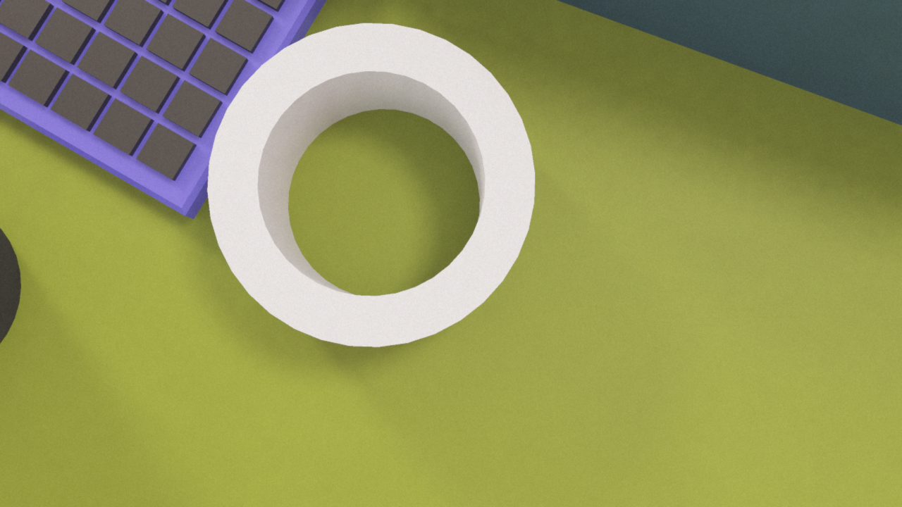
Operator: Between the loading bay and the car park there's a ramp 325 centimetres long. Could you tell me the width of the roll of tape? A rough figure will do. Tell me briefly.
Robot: Probably around 11 centimetres.
